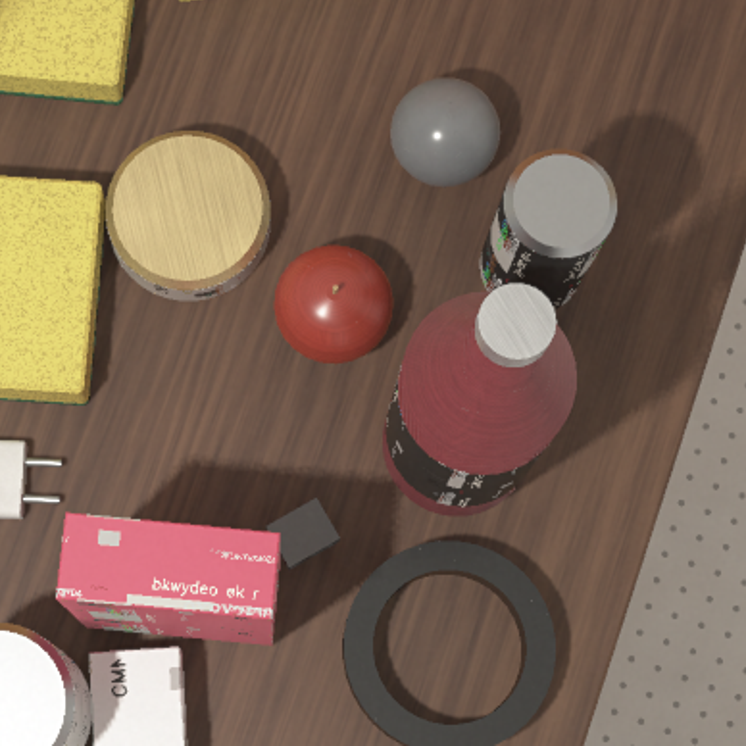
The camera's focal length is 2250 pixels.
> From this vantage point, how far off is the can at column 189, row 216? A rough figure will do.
1.16 meters
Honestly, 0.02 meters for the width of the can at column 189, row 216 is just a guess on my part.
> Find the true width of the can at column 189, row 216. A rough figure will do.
0.08 meters
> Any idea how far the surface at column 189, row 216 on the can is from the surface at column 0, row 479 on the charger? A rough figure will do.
0.17 meters
